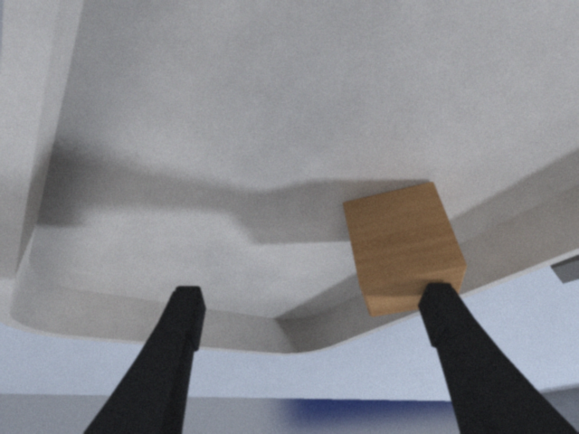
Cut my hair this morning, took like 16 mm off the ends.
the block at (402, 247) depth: 114 mm
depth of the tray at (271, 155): 108 mm
